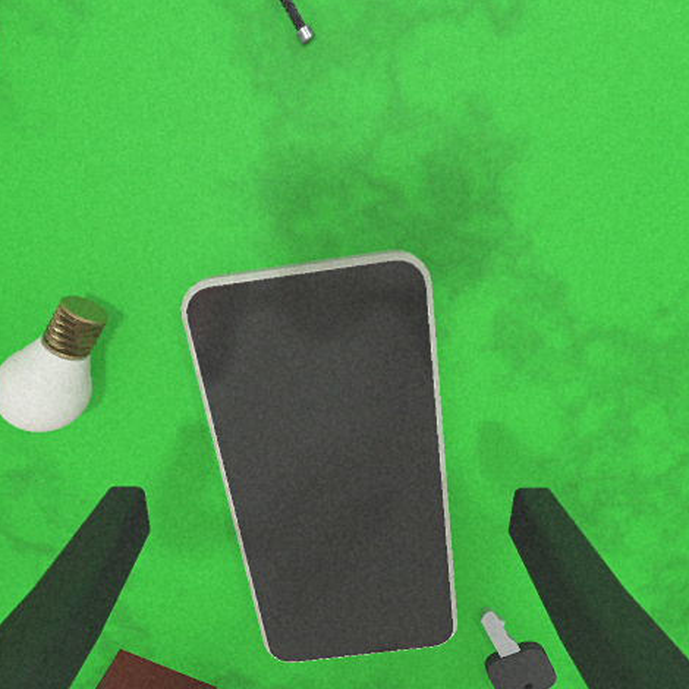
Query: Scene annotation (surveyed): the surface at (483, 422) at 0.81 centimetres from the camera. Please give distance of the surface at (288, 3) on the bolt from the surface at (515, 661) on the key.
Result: About 24.8 centimetres.
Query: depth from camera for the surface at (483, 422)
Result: I think there's been a mix-up: it looks like 17.4 centimetres, not 0.81 centimetres.
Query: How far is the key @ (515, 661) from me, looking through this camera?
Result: About 20.9 centimetres.
